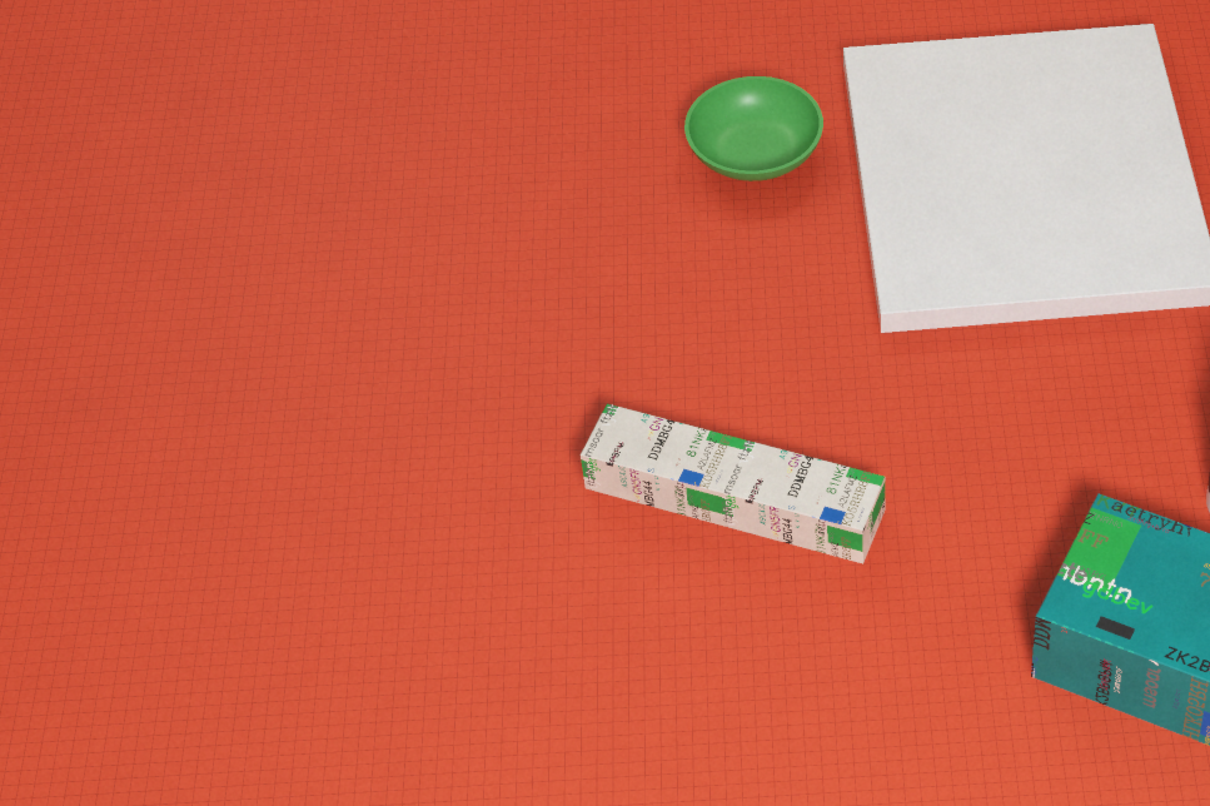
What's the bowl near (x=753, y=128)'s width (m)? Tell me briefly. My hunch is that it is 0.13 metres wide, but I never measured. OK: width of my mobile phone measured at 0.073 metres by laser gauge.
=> The bowl near (x=753, y=128) measures 0.1 metres across.
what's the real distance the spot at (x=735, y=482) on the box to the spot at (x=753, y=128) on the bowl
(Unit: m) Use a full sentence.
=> In the real scene, the spot at (x=735, y=482) on the box and the spot at (x=753, y=128) on the bowl are separated by 0.34 metres, point to point.
